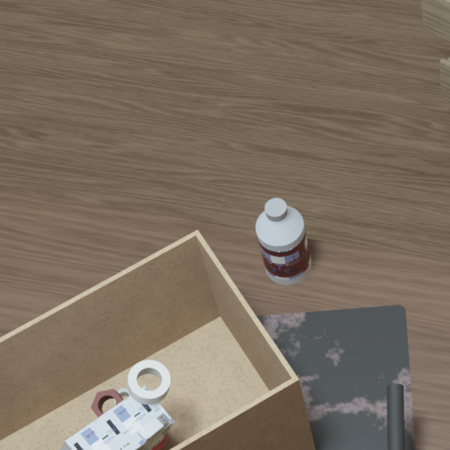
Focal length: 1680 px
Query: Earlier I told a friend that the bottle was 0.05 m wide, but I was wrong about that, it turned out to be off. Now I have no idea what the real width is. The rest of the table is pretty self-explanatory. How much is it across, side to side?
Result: 0.06 m
